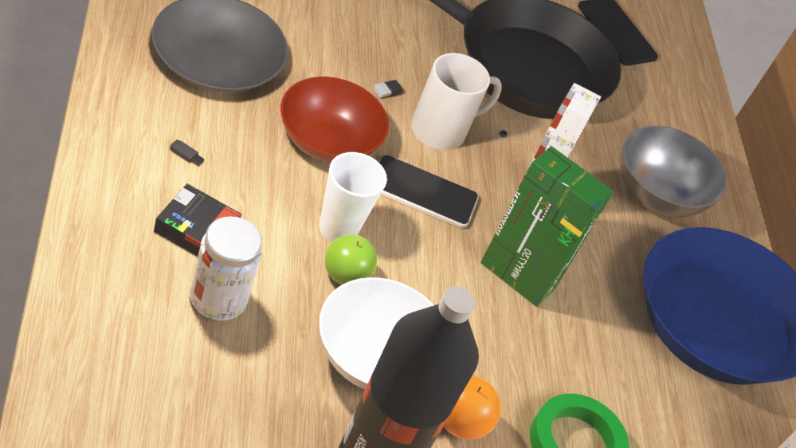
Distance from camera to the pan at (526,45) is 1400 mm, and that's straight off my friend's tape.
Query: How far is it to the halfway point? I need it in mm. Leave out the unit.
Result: 700
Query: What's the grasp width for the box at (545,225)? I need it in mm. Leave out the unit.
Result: 72
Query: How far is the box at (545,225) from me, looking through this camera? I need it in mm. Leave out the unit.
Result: 1102
